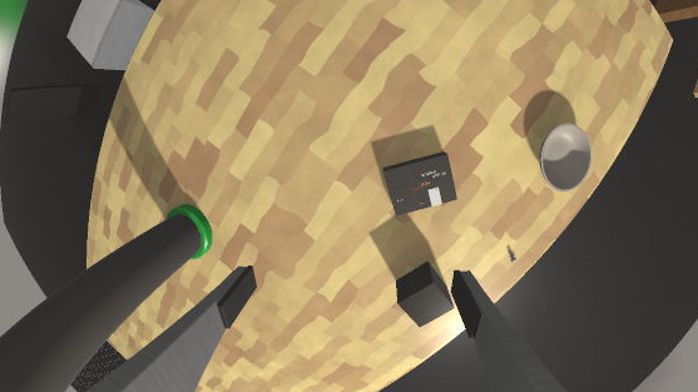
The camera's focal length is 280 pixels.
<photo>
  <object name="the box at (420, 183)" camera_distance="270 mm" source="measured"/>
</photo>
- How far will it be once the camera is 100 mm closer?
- 170 mm
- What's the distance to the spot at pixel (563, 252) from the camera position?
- 983 mm
